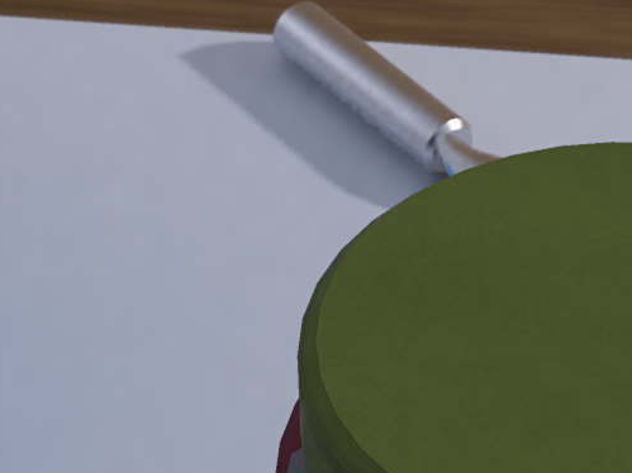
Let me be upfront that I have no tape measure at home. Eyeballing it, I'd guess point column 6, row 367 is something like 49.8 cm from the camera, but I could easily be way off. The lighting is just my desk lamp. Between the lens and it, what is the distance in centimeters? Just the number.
55
